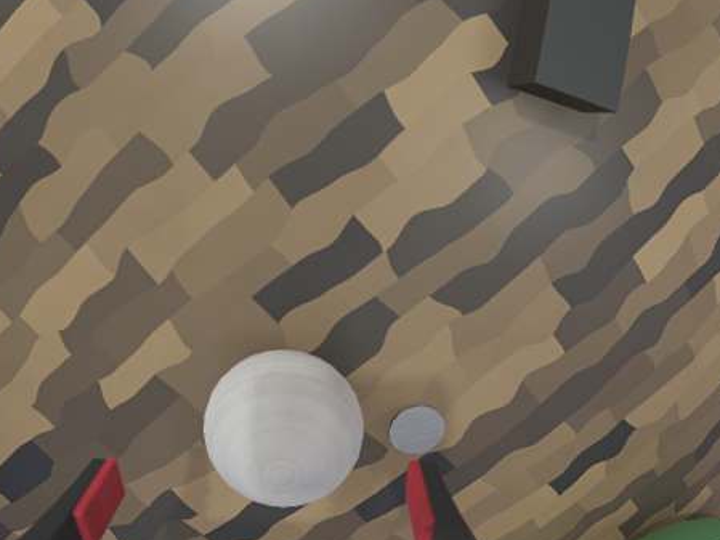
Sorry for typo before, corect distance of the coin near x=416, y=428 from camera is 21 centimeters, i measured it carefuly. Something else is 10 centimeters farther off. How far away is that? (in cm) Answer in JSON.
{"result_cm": 31}
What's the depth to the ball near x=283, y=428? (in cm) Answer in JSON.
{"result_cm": 14.8}
